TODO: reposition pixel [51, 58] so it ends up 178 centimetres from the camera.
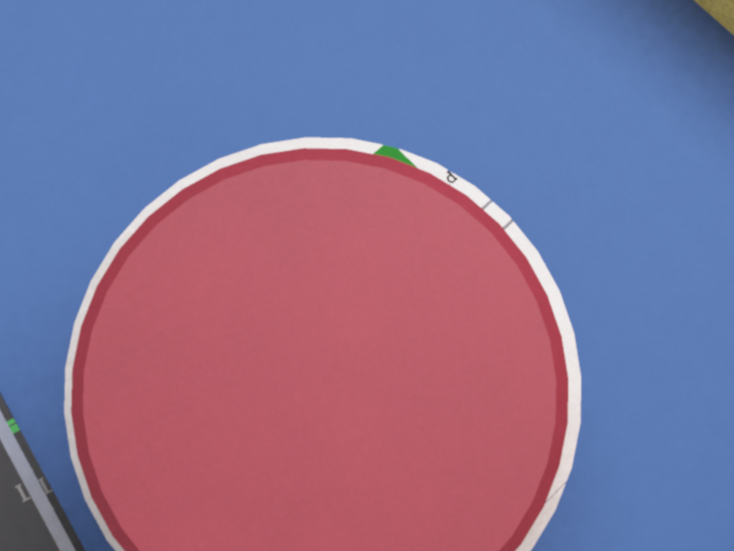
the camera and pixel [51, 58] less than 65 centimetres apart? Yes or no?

yes

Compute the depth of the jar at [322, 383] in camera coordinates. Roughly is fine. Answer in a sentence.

I'd estimate 38 centimetres.

